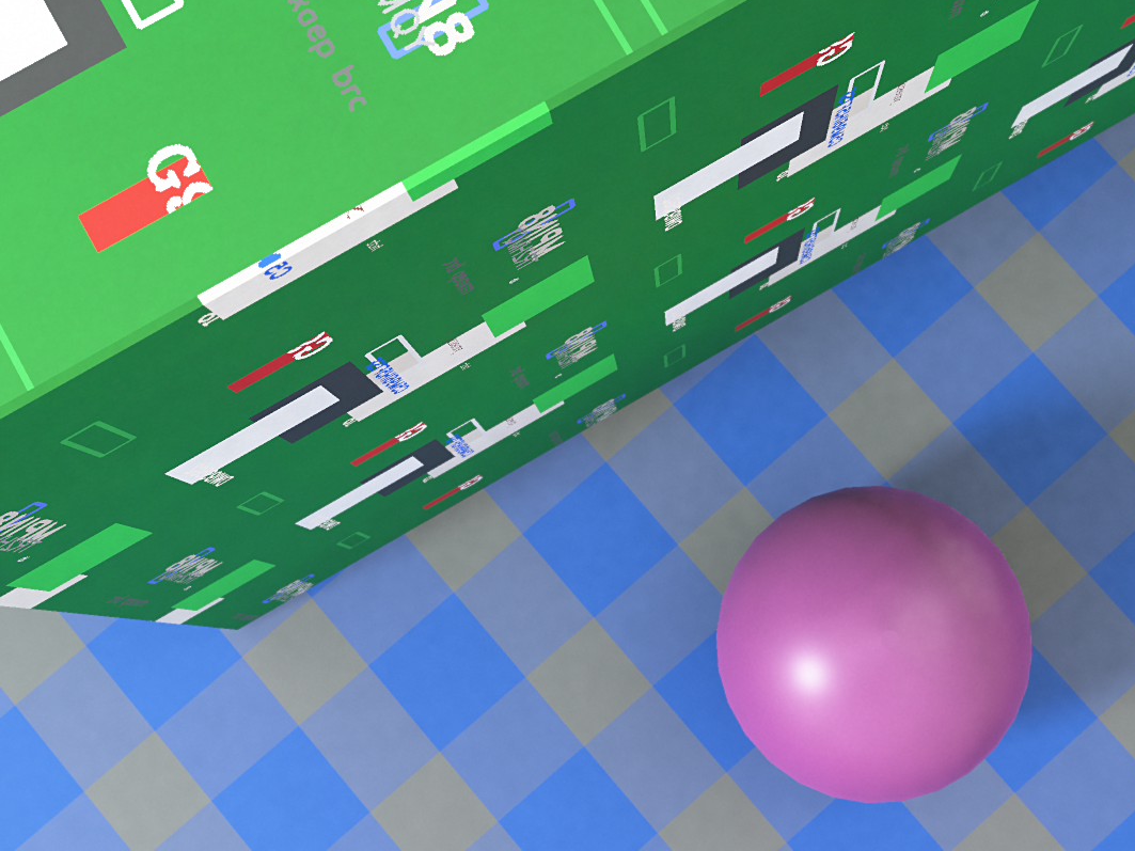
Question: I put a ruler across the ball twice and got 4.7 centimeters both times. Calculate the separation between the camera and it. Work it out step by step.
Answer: Physical span ≈ 4.7 cm, as given
Endpoints: (758, 748), (990, 540)
Span in pixels = √((990 − 758)² + (748 − 540)²) = 312 px
Focal length ≈ 1730 px
Depth = focal length × physical span / span in pixels = 1730 × 4.7 / 312 = 26.1 cm
